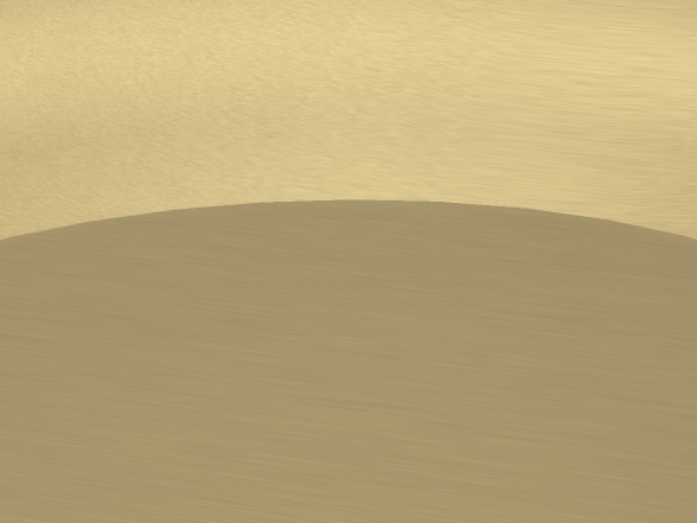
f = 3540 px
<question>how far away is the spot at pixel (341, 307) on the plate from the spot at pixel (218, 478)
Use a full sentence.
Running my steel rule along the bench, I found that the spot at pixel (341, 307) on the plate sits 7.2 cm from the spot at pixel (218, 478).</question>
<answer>Between the spot at pixel (341, 307) on the plate and the spot at pixel (218, 478), the distance is 7.2 cm.</answer>
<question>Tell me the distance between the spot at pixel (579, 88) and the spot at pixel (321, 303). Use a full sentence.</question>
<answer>The straight-line distance between the spot at pixel (579, 88) and the spot at pixel (321, 303) is 9 cm.</answer>
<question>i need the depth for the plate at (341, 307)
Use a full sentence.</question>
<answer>Seen from the camera, the plate at (341, 307) lies at a depth of 55 cm.</answer>
